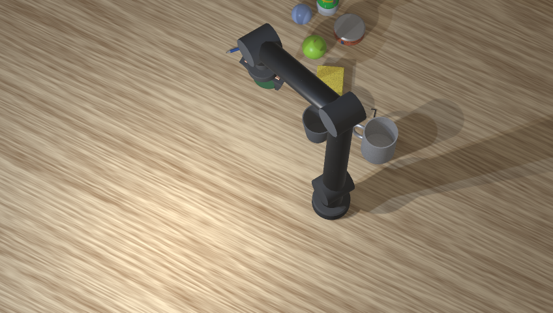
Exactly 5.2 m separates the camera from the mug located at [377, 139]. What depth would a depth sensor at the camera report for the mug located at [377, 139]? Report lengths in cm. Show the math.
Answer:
Distance = 520.0 cm (from the question)
Answer: 520.0 cm
